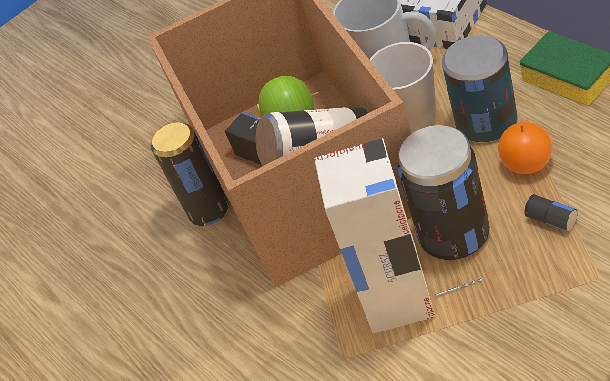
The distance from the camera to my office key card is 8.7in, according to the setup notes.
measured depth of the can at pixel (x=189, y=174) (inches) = 47
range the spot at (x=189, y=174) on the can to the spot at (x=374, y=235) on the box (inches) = 12
